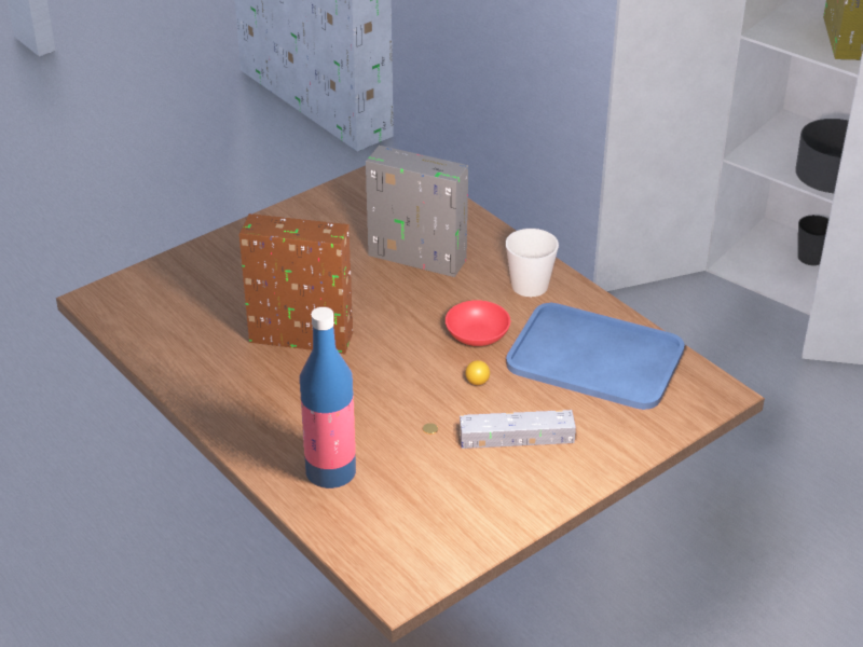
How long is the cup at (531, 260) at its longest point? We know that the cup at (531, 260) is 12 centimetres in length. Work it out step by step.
Real size ≈ 12.0 cm (from the question)
There's nothing to calculate: the length is 12.0 cm.
